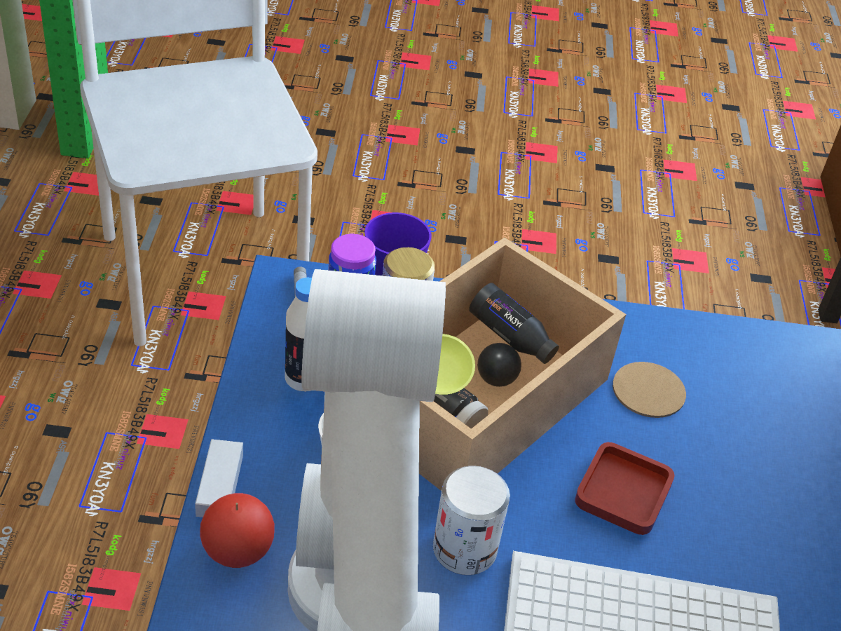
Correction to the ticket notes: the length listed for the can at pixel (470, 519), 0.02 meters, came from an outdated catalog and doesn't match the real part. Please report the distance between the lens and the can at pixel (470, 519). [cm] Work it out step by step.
True size ≈ 12.6 cm
Edges: (458, 573), (481, 467)
Size in the image = √((481 - 458)² + (573 - 467)²) = 108 px
Focal length ≈ 1210 px
Distance from the camera = focal length · true size / size in the image = 1210 · 12.6 / 108 = 141.2 cm
